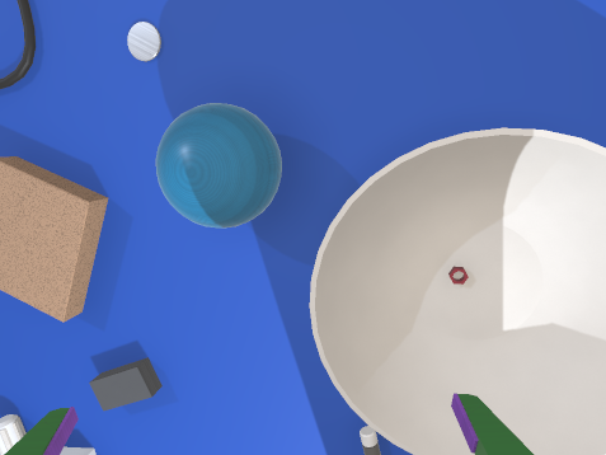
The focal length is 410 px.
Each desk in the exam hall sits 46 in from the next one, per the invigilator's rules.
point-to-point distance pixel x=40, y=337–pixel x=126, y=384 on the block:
4 in
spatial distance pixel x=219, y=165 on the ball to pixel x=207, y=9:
5 in
